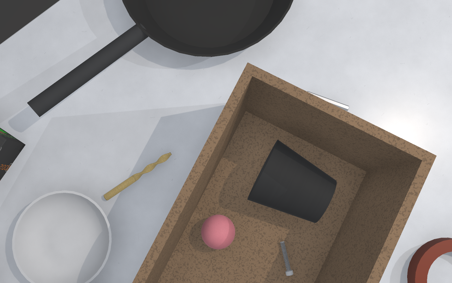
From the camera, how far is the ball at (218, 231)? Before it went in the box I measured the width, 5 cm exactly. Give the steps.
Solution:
True size ~ 5.0 cm (given)
Opposite edges: (201, 232), (235, 232)
Apparent size = 235 - 201 = 34 px
Focal length ~ 430 px
Distance from the camera = focal length * true size / apparent size = 430 * 5.0 / 34 = 63.2 cm
